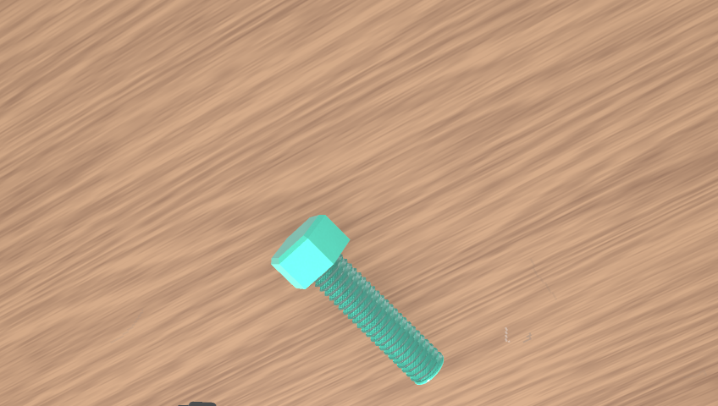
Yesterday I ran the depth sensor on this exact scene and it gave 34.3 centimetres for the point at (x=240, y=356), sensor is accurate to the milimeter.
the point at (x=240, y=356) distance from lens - 34.3 centimetres
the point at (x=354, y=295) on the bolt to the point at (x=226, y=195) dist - 7.8 centimetres
